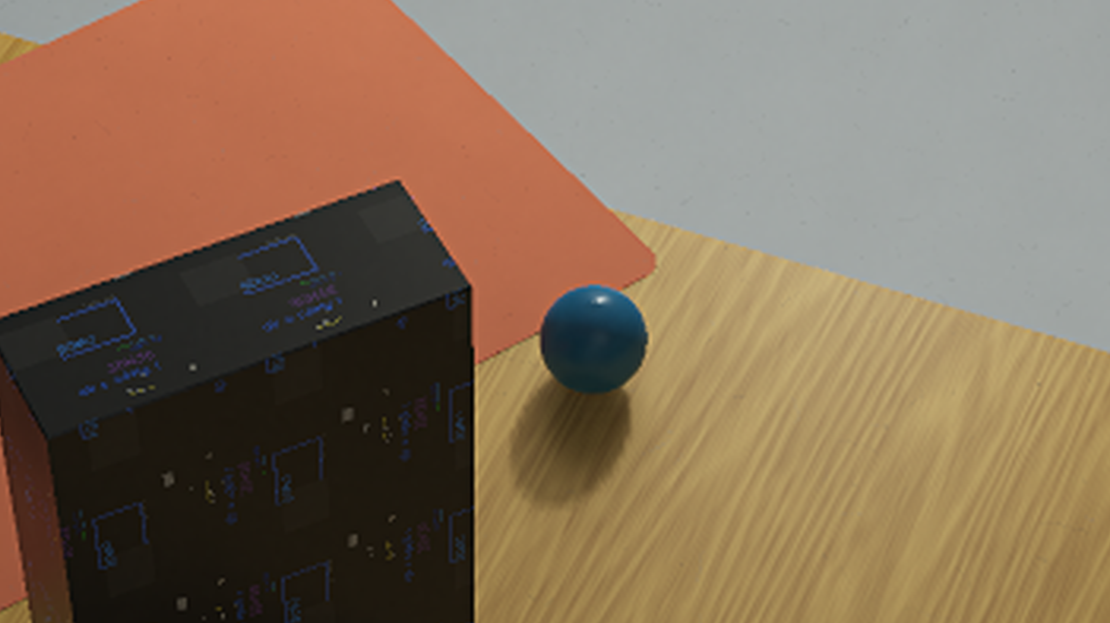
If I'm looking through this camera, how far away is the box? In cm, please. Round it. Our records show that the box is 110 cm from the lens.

Using the given value, 110 cm.

